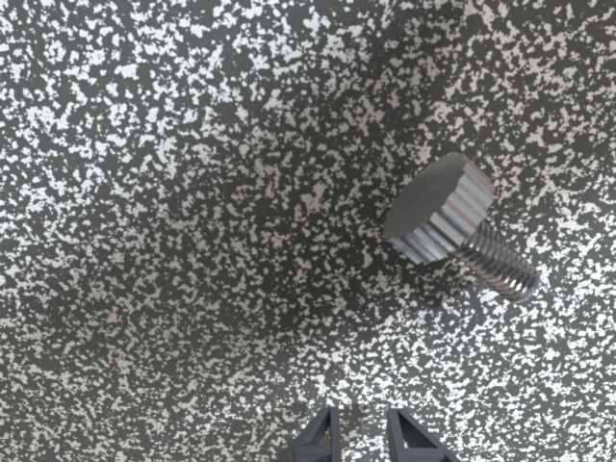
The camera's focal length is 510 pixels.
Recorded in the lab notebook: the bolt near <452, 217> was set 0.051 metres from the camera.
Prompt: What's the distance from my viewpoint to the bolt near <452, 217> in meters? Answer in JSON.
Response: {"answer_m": 0.051}

